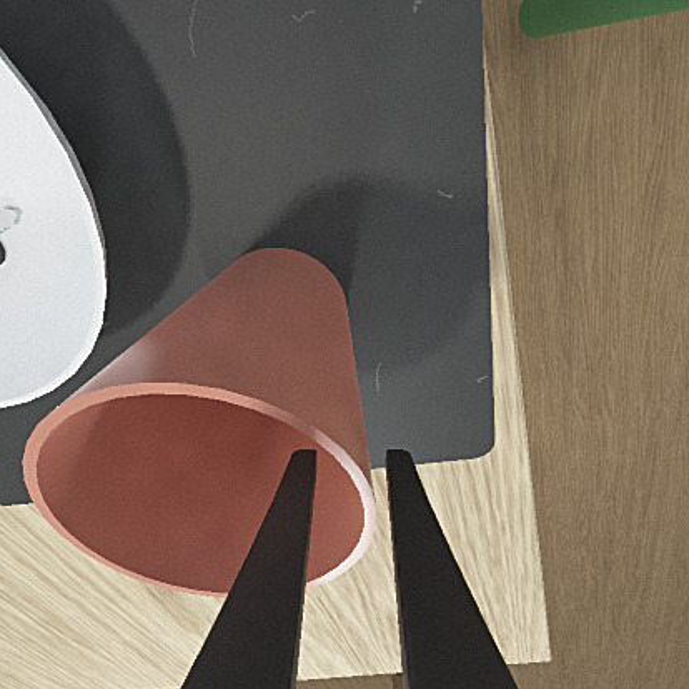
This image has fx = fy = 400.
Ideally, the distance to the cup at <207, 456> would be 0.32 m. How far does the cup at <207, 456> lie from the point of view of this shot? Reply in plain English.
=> Approximately 0.16 m.
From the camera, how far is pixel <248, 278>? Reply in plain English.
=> It's 0.138 m away.
